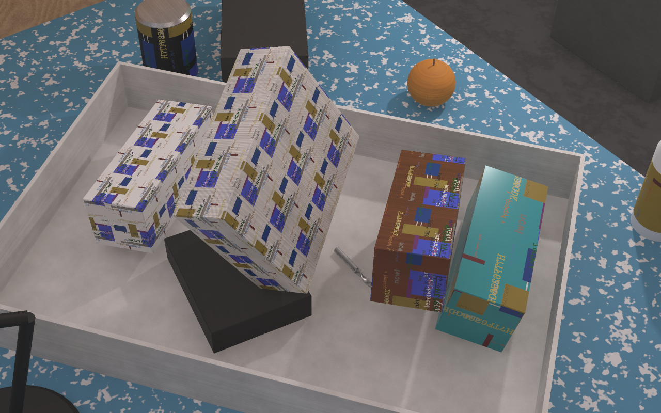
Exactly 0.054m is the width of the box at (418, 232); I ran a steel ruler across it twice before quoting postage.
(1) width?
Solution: 0.054m
